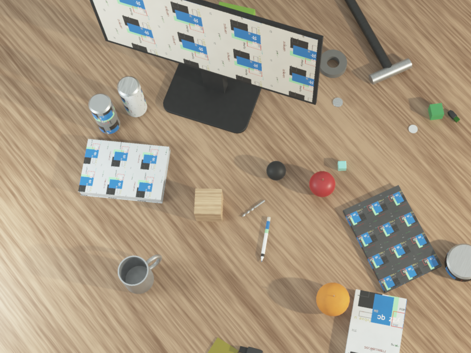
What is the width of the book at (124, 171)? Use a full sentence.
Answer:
The width across the book at (124, 171) works out to 0.5 feet.
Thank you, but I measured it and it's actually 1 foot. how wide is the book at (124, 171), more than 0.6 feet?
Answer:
Yes.
